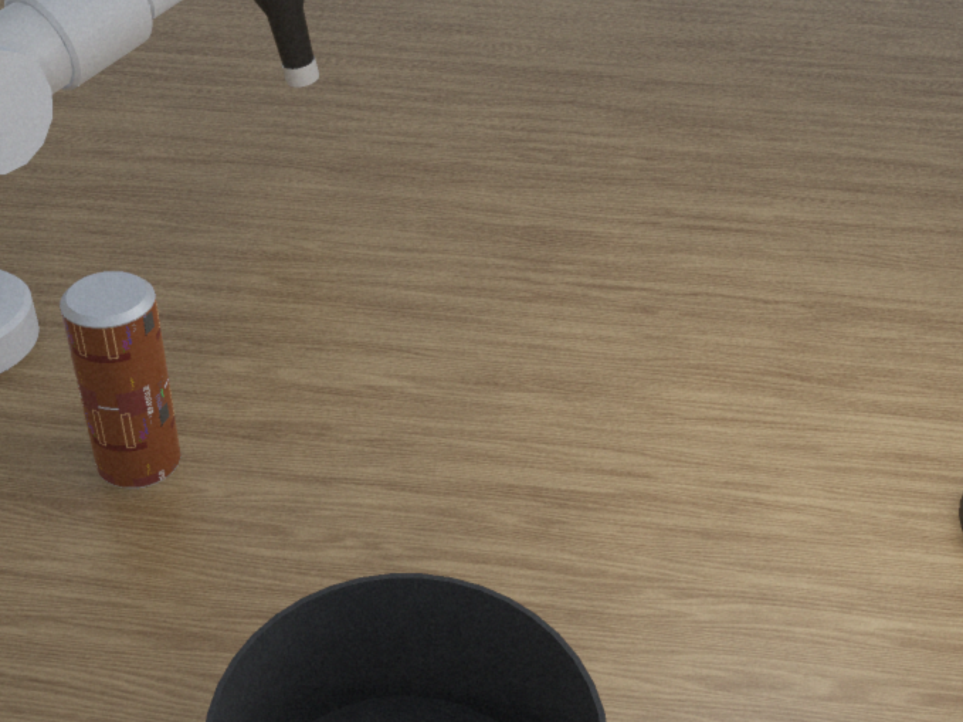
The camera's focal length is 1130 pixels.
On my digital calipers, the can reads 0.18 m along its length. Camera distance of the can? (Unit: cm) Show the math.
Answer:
Real size: about 18.0 cm, as given
Endpoints: (101, 272), (148, 485)
Apparent size = sqrt((148 - 101)^2 + (485 - 272)^2) = 218 px
Depth = focal length * real size / apparent size = 1130 * 18.0 / 218 = 93.3 cm
